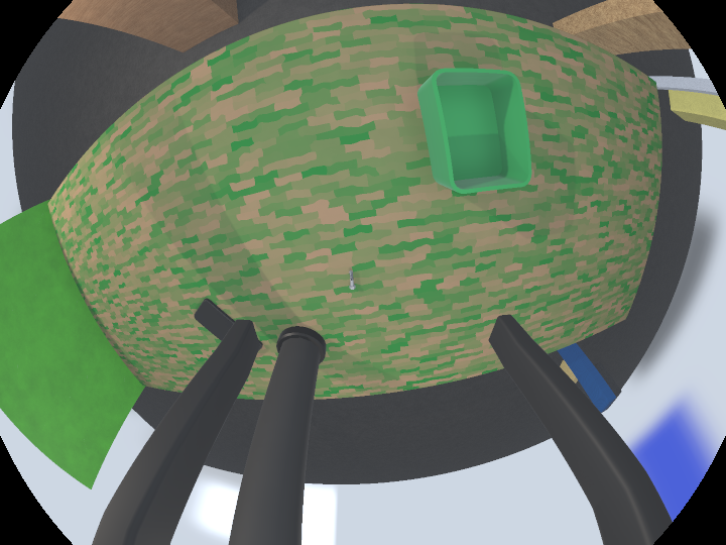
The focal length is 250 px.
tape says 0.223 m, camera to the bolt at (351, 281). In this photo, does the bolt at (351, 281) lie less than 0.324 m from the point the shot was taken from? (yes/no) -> yes
